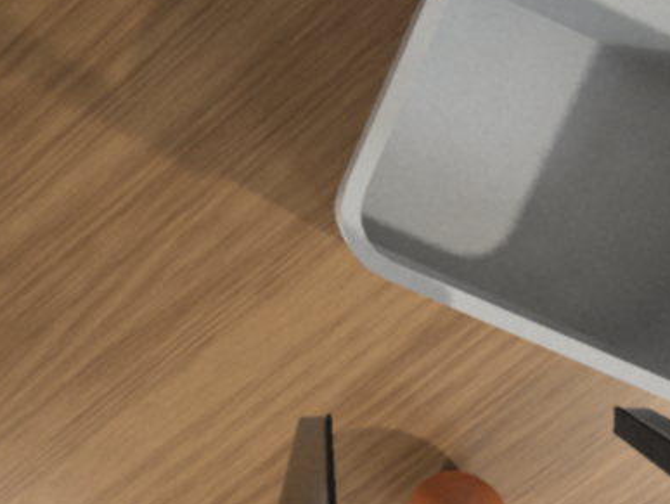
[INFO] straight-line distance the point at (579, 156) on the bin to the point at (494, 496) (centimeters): 13
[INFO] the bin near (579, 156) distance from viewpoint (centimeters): 21
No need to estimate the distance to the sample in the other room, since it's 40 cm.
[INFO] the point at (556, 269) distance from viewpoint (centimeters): 21
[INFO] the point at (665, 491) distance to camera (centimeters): 22
